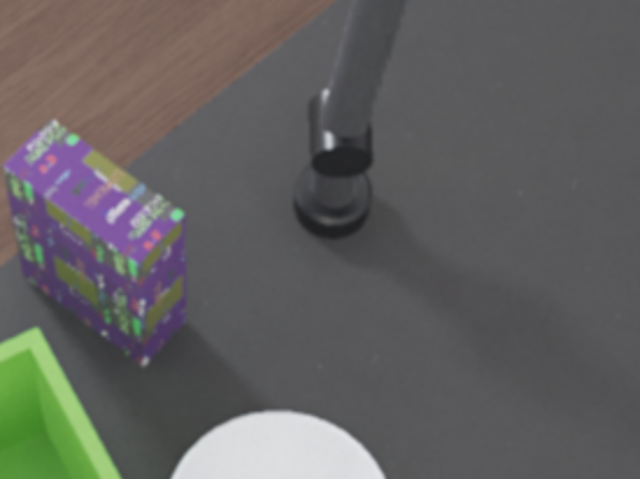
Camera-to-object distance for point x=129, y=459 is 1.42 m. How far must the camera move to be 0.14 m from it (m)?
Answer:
1.28 m
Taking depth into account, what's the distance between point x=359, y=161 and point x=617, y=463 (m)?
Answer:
Approximately 0.3 m
